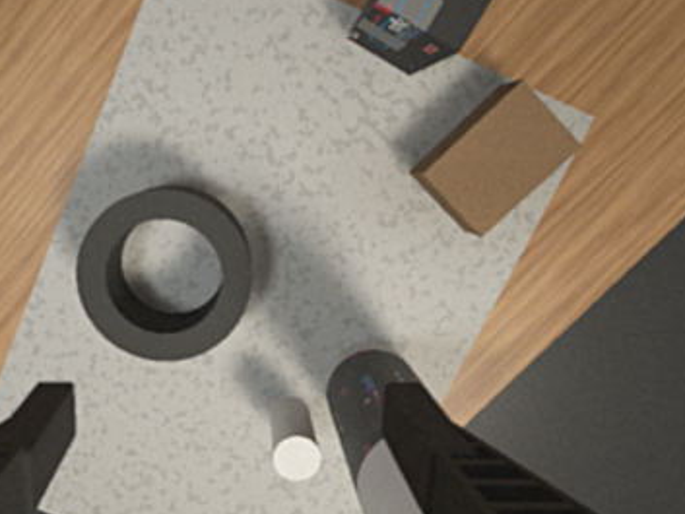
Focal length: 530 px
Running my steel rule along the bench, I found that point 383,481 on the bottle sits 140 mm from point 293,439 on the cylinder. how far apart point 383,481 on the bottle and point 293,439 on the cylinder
140 mm
